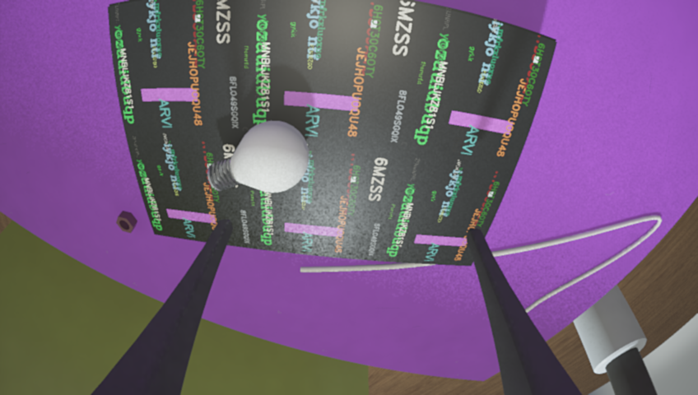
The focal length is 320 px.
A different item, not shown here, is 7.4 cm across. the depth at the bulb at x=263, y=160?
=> About 10.5 cm.
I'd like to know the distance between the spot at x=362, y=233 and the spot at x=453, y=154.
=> About 5.9 cm.
